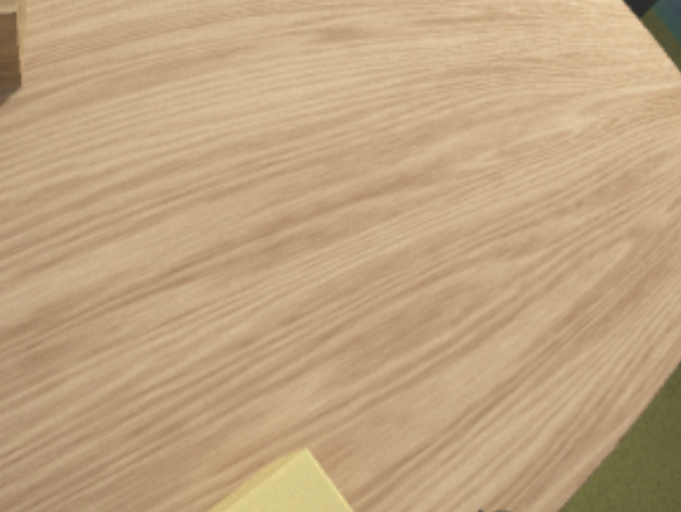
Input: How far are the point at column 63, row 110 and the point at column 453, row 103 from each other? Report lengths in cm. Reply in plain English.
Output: approx 17.2 cm
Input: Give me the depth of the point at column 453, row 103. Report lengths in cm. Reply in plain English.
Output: I'd estimate 25.6 cm.
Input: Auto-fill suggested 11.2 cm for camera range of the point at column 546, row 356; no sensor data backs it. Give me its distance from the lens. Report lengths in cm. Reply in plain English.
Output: That's 21 cm.
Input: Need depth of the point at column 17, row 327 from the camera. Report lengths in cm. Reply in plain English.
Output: Approximately 13.5 cm.
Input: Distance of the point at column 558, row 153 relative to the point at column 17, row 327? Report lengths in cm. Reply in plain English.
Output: It comes to 26.1 cm.
